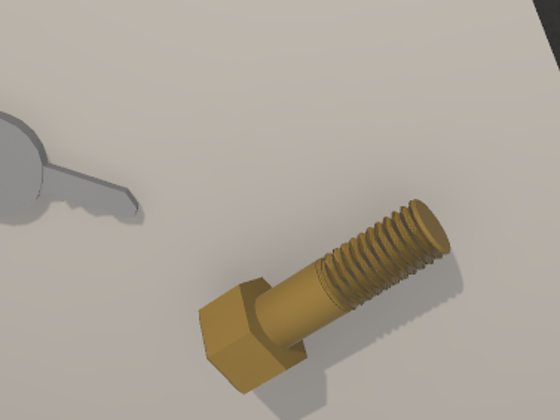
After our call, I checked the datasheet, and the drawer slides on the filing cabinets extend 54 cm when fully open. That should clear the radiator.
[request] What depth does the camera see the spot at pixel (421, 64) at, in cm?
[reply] 14 cm.
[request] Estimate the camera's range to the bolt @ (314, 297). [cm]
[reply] 15 cm.
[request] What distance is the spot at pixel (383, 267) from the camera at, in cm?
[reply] 15 cm.
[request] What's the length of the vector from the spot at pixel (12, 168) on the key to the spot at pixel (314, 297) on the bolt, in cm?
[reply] 6 cm.
